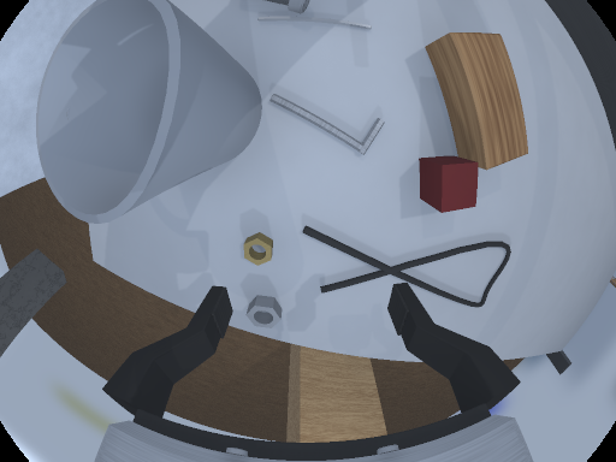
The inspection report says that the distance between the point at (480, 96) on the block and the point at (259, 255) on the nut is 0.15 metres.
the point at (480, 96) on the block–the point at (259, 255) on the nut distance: 0.15 metres
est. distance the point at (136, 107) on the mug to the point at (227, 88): 0.063 metres
